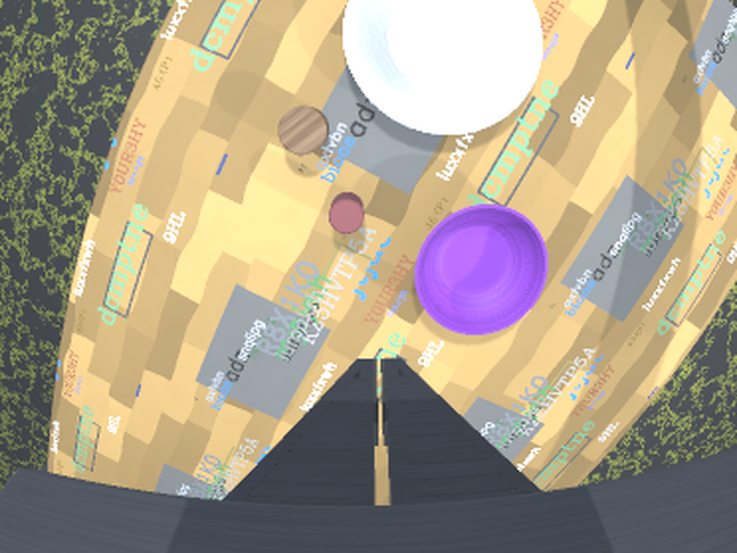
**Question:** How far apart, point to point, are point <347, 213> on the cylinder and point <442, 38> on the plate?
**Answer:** Roughly 0.157 m

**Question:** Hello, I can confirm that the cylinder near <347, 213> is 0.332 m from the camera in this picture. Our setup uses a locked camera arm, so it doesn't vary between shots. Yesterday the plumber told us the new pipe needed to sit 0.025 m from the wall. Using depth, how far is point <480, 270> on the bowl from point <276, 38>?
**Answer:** Roughly 0.257 m

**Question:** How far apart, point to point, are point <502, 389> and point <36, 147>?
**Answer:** Roughly 1.238 m

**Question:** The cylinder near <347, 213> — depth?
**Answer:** 0.332 m

